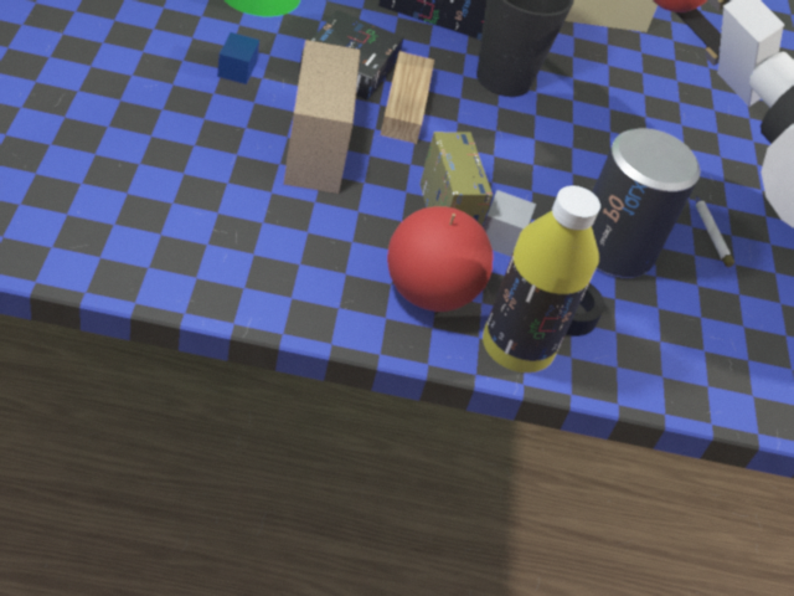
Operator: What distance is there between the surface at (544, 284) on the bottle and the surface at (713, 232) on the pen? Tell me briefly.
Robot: Around 0.286 m.
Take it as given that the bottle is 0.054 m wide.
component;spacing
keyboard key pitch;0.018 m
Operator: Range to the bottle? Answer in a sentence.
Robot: The camera is 0.753 m from the bottle.
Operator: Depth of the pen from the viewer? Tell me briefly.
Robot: 0.956 m from the camera.
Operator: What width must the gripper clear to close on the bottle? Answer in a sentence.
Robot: The answer is 0.054 m.
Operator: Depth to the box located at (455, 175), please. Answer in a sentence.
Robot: The depth is 0.863 m.
